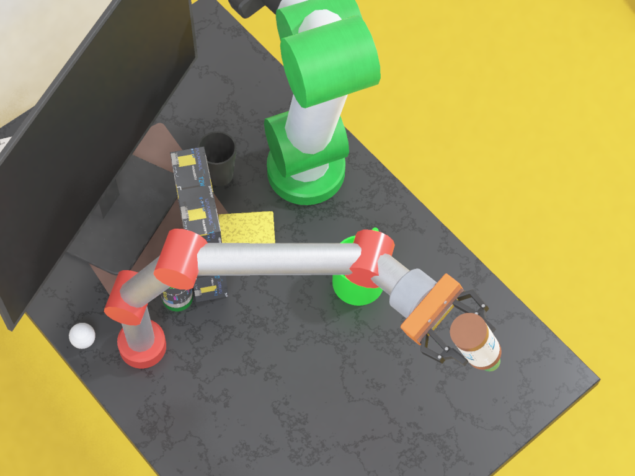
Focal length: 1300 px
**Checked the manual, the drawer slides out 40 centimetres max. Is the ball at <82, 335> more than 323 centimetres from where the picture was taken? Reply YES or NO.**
NO

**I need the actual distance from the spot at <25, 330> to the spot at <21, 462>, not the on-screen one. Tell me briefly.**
33 centimetres

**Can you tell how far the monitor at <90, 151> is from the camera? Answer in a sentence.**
The depth is 205 centimetres.

